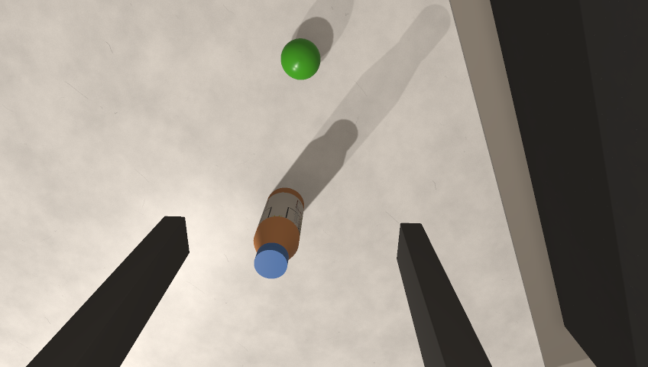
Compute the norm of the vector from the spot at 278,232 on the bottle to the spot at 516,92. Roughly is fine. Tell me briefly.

Around 113 centimetres.

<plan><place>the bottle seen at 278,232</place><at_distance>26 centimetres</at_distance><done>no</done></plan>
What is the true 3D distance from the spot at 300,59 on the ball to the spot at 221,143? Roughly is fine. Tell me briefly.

roughly 14 centimetres

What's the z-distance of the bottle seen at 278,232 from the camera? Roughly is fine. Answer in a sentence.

The camera is 38 centimetres from the bottle seen at 278,232.

